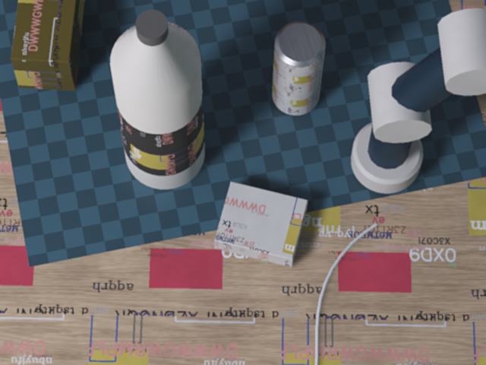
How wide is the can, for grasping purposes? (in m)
0.05 meters.
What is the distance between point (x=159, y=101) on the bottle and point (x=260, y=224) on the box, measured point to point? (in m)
0.23 meters.
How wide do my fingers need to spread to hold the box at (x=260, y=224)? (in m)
0.09 meters.
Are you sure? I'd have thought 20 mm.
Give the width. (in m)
0.09 meters.
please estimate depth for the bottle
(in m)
1.53 meters.
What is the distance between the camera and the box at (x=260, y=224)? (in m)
1.7 meters.
